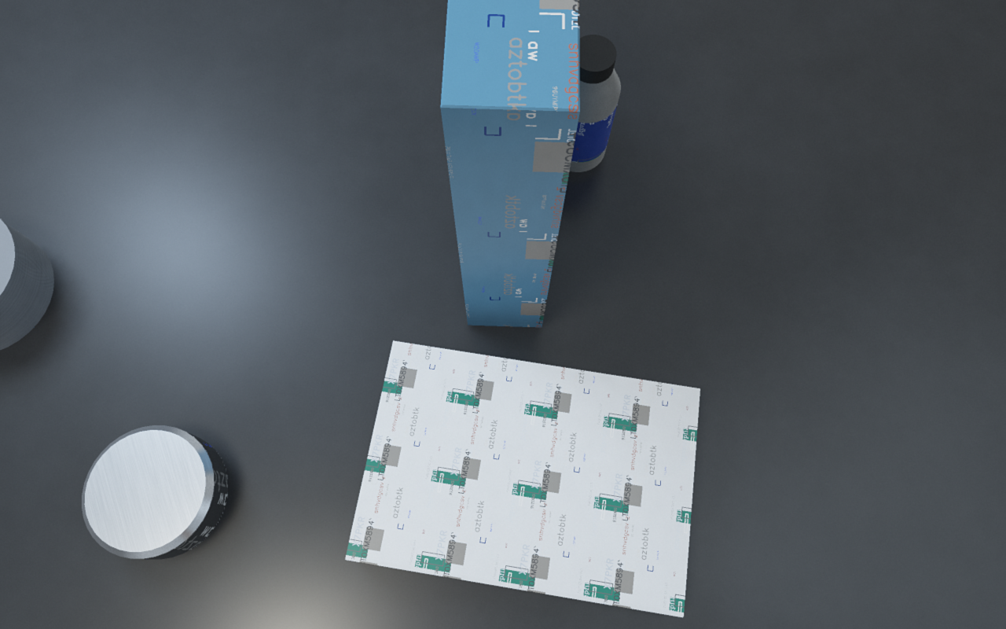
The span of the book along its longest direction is 21 cm.
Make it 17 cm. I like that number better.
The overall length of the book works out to 21 cm.
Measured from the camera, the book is 48 cm away.
